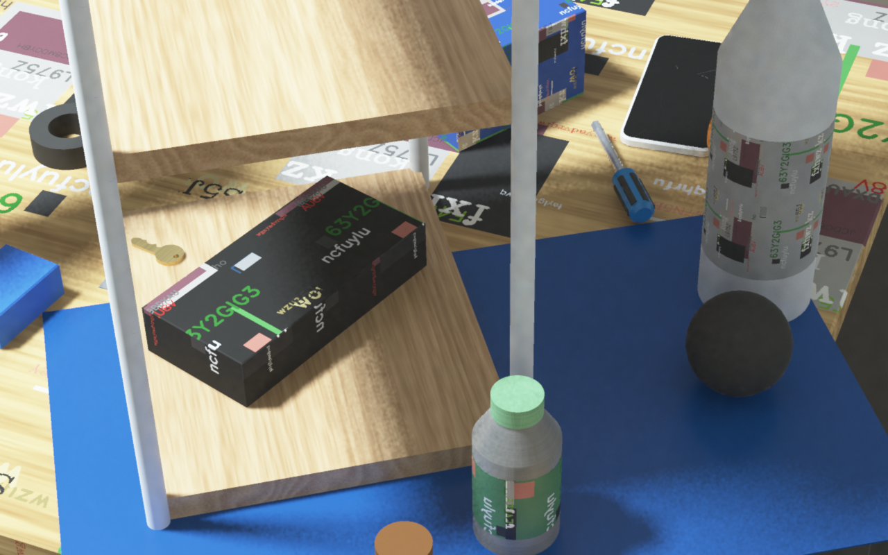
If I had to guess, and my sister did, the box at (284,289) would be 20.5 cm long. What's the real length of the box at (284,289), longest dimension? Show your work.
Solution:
Distance ≈ 125.4 cm
Endpoints: (180, 369), (387, 205)
Span in the image = √((387 − 180)² + (369 − 205)²) = 264 px
Focal length ≈ 1930 px
Physical span = distance × span in the image ÷ focal length = 125.4 × 264 ÷ 1930 = 17.2 cm
